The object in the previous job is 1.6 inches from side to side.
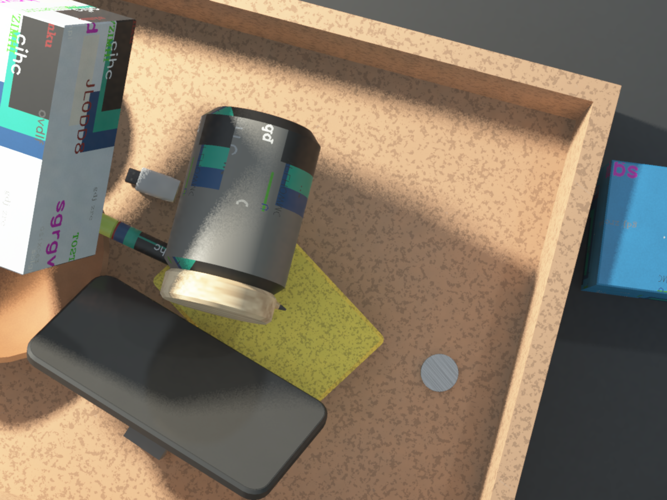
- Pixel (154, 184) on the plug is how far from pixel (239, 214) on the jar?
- 4.4 inches
